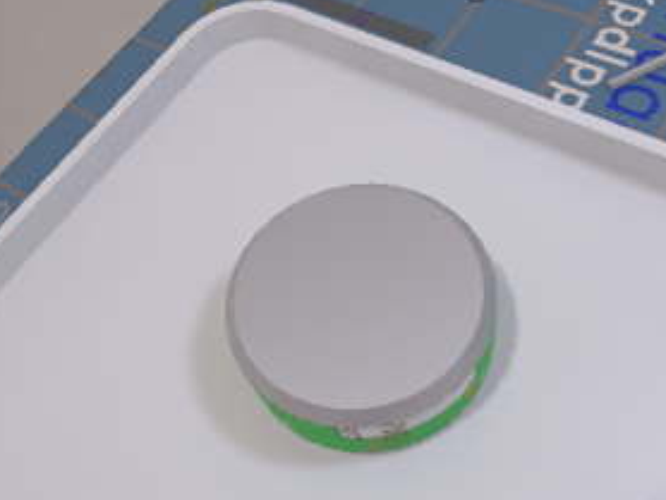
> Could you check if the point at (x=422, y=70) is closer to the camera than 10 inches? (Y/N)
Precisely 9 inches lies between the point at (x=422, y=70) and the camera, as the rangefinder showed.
Y.
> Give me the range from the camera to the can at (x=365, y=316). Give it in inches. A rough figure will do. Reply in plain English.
It's 7 inches away.
